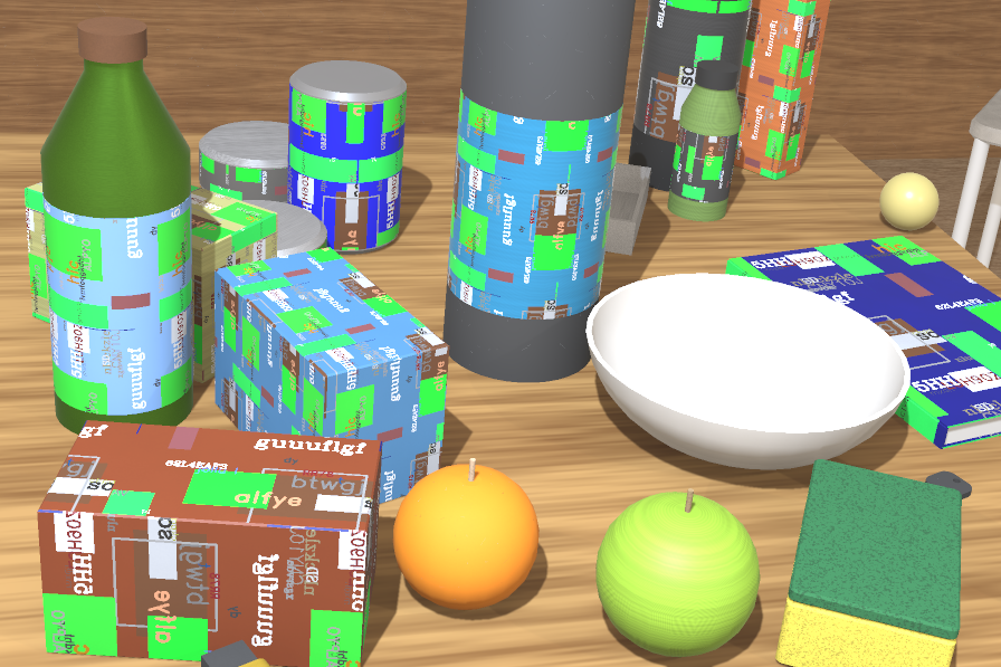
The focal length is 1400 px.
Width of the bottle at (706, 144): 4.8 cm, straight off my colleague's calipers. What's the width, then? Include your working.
Actual span: about 4.8 cm (as stated)
So the width is 4.8 cm.
